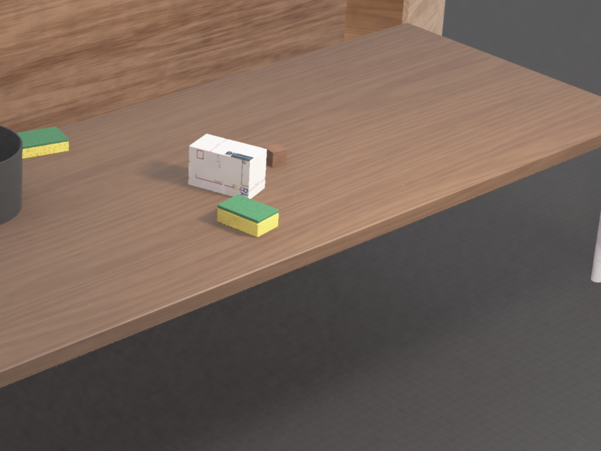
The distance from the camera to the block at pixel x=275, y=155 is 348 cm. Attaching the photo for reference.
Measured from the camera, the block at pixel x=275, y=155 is 348 cm away.
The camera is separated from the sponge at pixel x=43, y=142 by 351 cm.
